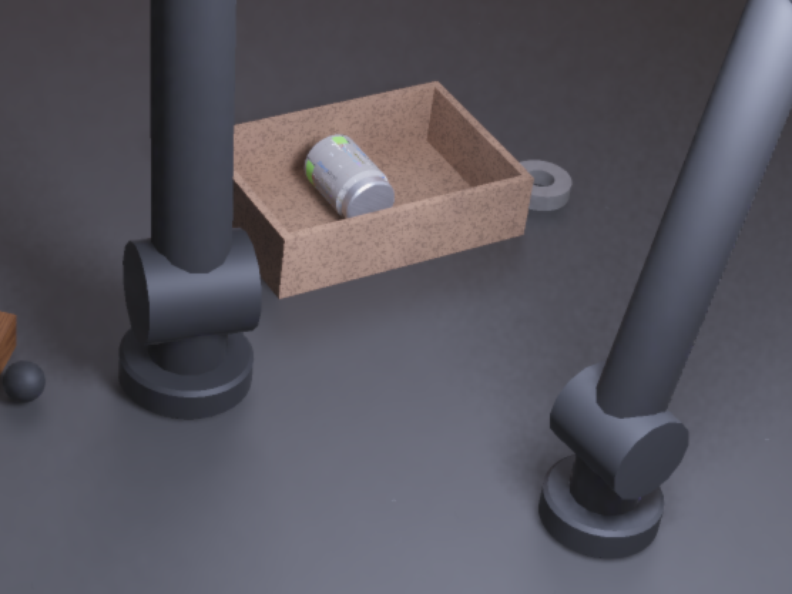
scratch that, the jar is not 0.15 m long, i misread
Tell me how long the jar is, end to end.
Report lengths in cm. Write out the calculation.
Distance from the camera ≈ 233.4 cm
Opposite edges: (317, 143), (375, 210)
Size in pixels = √((375 - 317)² + (210 - 143)²) = 89 px
Focal length ≈ 2200 px
Real size = distance from the camera × size in pixels / focal length = 233.4 × 89 / 2200 = 9.4 cm
